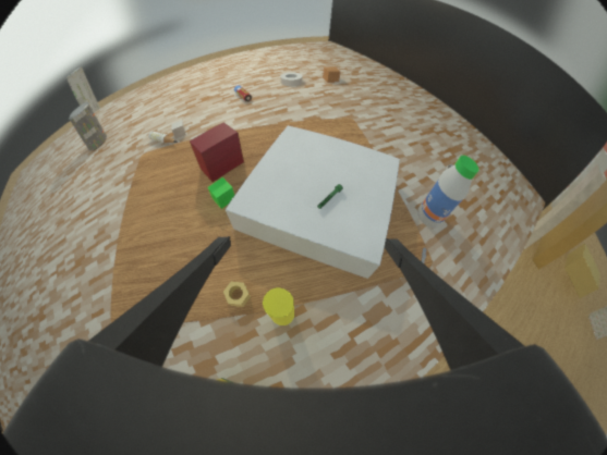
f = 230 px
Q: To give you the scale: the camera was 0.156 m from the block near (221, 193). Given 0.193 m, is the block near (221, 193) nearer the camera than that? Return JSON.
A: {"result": true}
